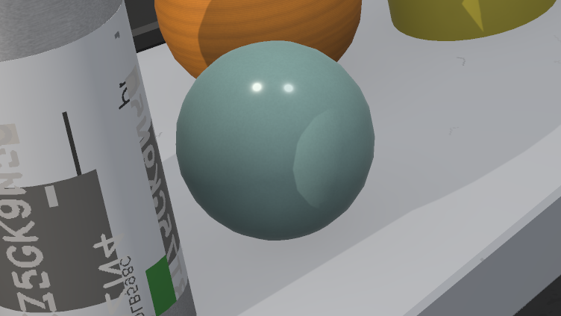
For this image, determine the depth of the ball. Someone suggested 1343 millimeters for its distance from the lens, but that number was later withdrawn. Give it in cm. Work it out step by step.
True size ≈ 6.6 cm
Edge pixels: (177, 160), (372, 121)
Size in the image = √((372 - 177)² + (160 - 121)²) = 199 px
Focal length ≈ 3130 px
Distance from the camera = focal length × true size / size in the image = 3130 × 6.6 / 199 = 103.8 cm
